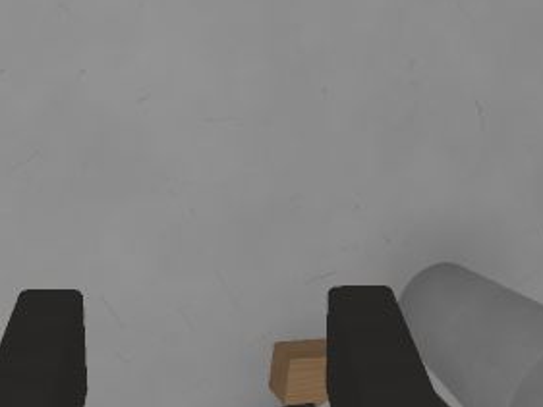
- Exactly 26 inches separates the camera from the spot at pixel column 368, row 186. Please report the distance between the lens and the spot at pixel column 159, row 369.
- About 25.2 inches
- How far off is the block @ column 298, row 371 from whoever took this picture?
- About 25.8 inches
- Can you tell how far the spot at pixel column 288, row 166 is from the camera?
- About 24.9 inches
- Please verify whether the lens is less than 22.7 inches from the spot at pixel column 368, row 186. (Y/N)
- N
